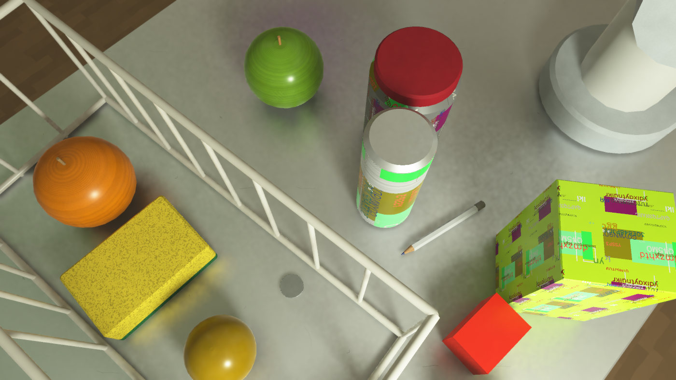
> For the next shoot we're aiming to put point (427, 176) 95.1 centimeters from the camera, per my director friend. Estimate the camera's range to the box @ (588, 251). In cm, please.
Looks like 30.3 centimeters.
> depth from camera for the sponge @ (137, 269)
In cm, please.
Around 40 centimeters.
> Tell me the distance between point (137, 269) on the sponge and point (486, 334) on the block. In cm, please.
That's roughly 29 centimeters.
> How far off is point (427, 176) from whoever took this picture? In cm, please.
That's 46.9 centimeters.
